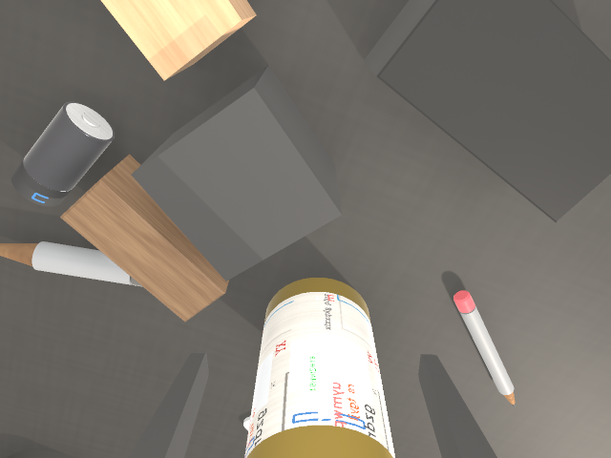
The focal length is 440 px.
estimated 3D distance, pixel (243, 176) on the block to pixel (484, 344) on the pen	198 mm
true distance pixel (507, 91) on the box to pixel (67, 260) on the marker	237 mm
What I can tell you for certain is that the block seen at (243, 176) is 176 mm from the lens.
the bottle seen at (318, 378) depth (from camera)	199 mm
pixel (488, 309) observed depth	281 mm
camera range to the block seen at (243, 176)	176 mm
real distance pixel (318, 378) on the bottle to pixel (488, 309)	139 mm
